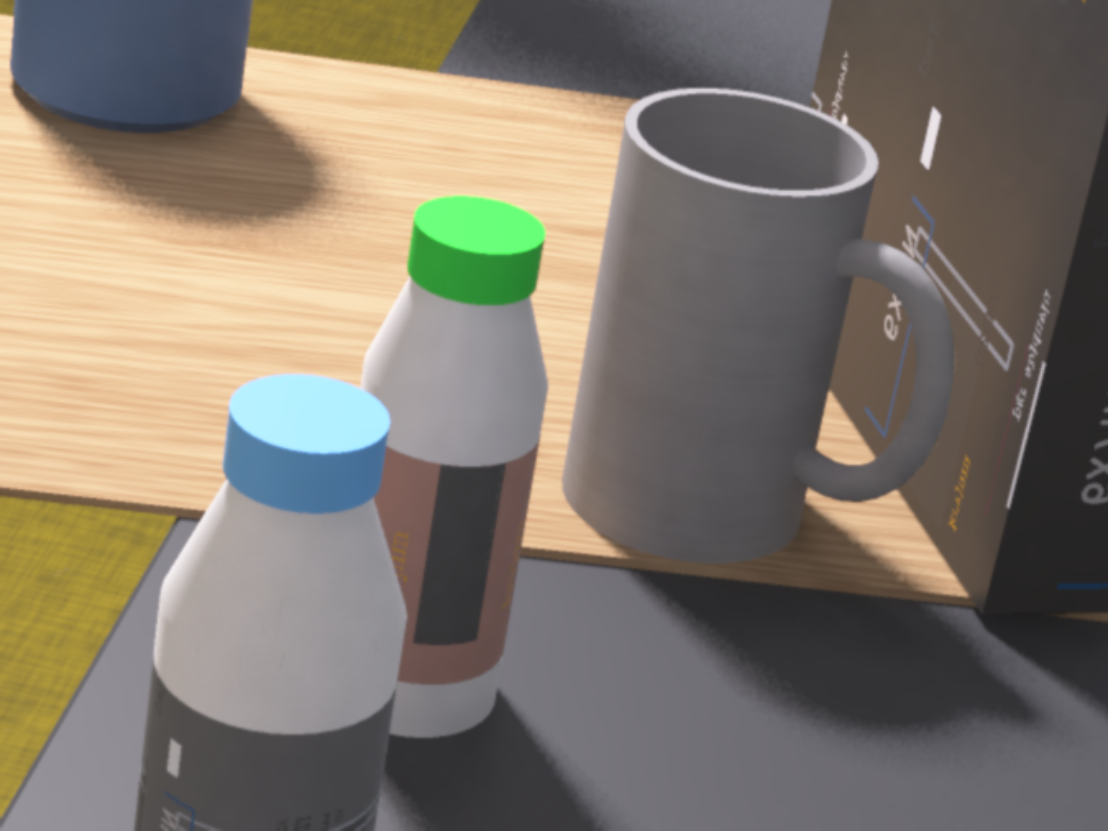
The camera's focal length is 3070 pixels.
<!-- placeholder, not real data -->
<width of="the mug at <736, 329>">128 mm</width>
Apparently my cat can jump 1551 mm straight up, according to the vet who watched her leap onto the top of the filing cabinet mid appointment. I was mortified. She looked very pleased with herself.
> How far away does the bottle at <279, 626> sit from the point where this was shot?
572 mm.
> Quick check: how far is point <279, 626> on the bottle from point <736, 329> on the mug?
It comes to 242 mm.
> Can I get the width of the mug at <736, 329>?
Just about 97 mm.
